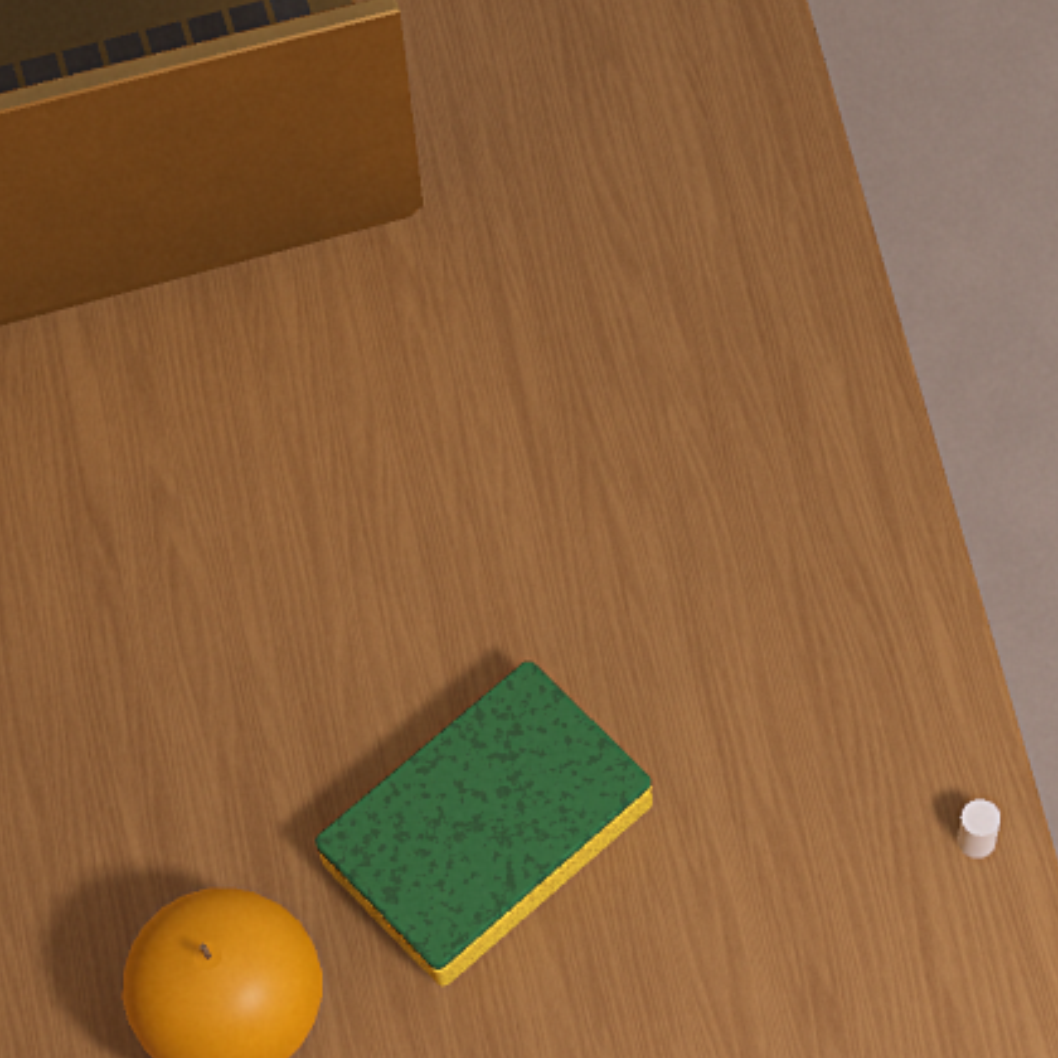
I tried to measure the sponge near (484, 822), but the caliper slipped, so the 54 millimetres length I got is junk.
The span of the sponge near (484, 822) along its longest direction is 117 millimetres.
